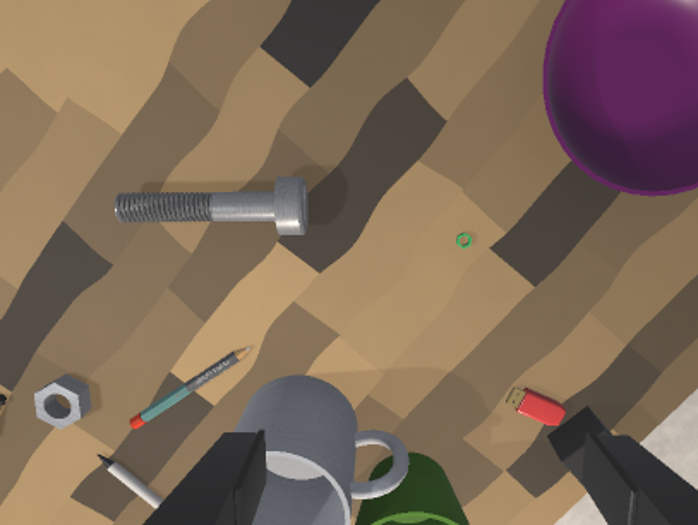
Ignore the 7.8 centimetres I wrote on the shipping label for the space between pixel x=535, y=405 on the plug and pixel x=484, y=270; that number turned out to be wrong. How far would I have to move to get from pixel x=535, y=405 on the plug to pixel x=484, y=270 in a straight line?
10.8 centimetres
